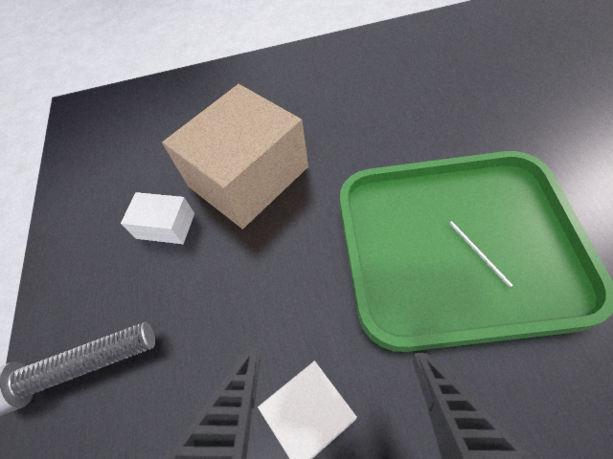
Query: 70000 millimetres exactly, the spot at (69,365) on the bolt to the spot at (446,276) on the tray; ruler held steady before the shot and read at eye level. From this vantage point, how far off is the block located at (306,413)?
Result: 220 millimetres.
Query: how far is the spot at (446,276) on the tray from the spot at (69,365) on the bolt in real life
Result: 70000 millimetres can't be right. It looks like about 269 millimetres.
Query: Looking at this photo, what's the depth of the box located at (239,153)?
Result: 282 millimetres.
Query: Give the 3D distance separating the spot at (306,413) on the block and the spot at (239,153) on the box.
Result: 184 millimetres.
